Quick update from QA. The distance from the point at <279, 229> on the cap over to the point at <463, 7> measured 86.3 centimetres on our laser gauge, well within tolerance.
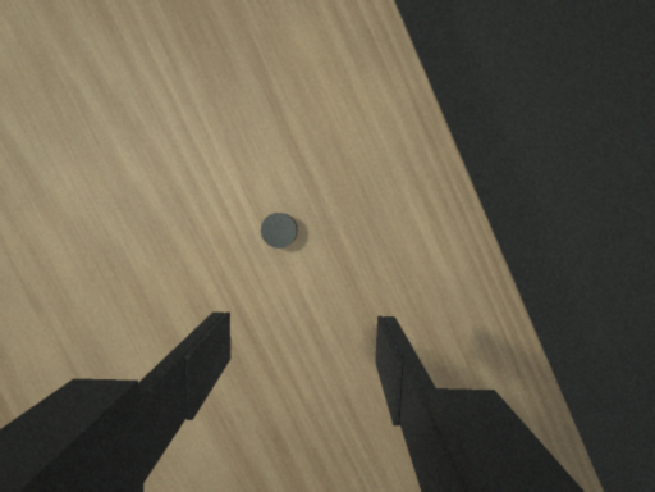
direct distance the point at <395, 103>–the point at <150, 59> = 14.2 centimetres.
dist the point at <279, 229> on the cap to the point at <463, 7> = 86.3 centimetres.
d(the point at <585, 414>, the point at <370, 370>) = 96.1 centimetres.
